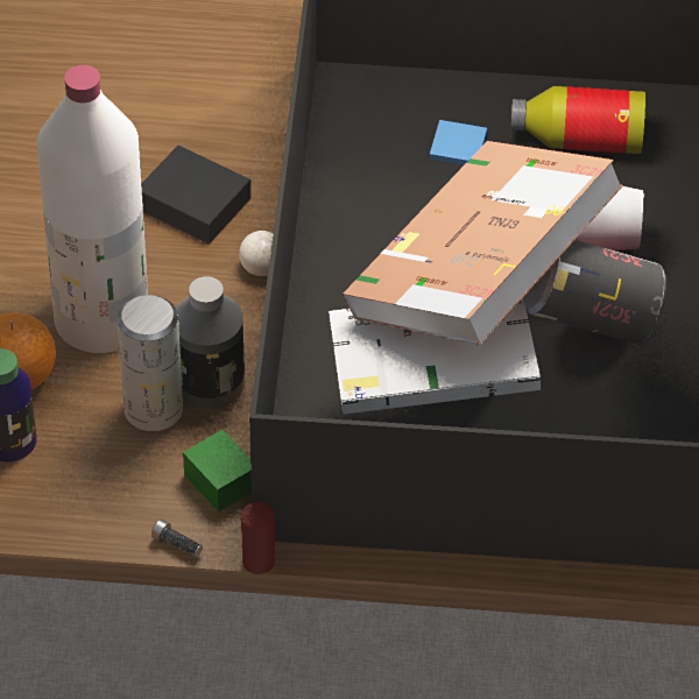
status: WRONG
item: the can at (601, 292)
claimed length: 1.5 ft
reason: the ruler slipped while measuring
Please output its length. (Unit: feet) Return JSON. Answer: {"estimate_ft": 0.4}
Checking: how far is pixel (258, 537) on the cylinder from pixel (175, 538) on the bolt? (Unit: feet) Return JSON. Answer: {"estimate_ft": 0.3}
